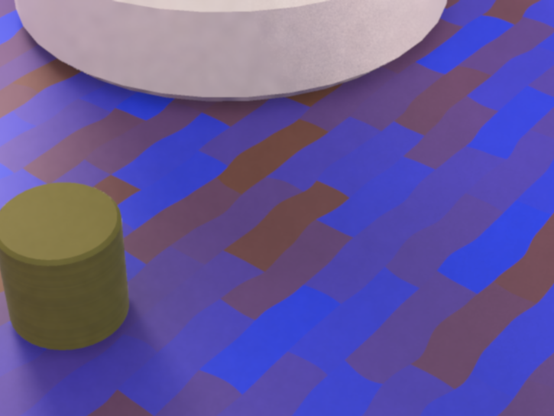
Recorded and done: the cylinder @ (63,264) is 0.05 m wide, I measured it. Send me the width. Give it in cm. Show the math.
Actual size = 5.0 cm (your figure)
There's nothing to calculate: the width is 5.0 cm.
